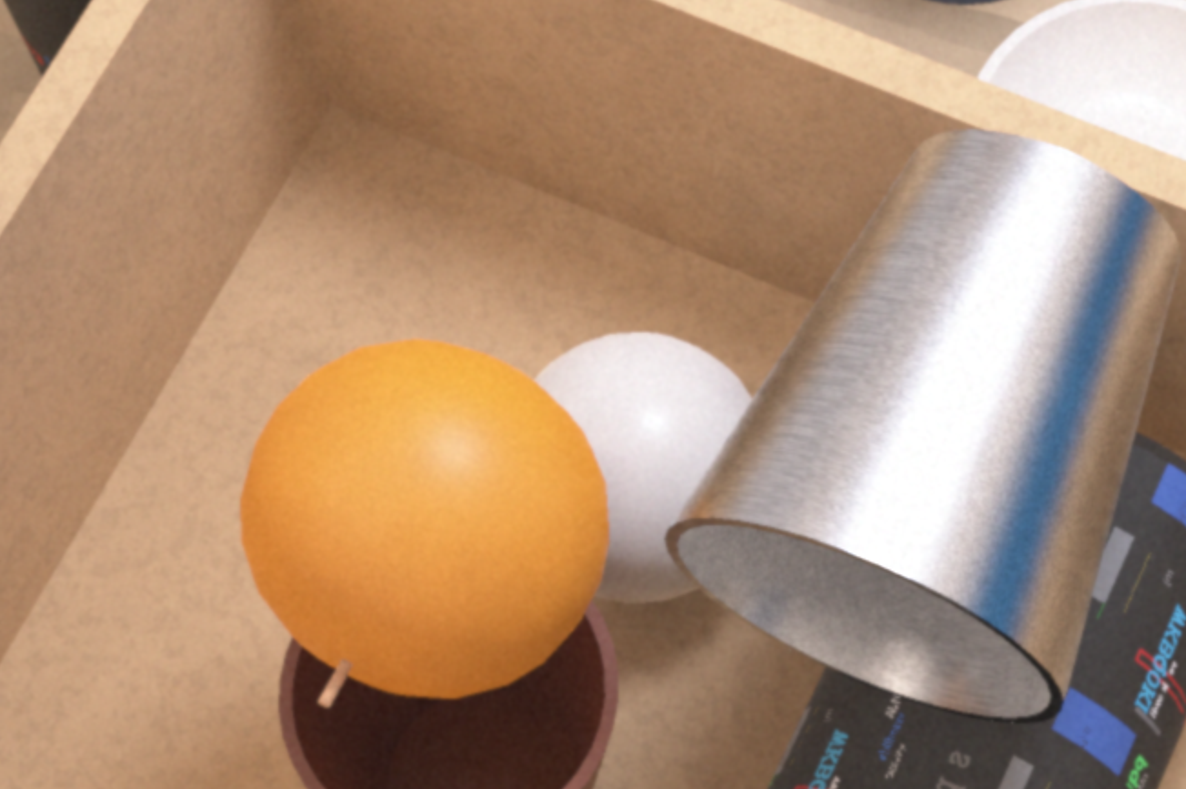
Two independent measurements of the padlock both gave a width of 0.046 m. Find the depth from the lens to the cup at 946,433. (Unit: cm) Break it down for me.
Real span: about 7.4 cm
Opposite edges: (776, 364), (1126, 464)
Apparent span = sqrt((1126 - 776)^2 + (464 - 364)^2) = 364 px
Focal length: about 2540 px
Distance from the camera = focal length * real span / apparent span = 2540 * 7.4 / 364 = 51.6 cm
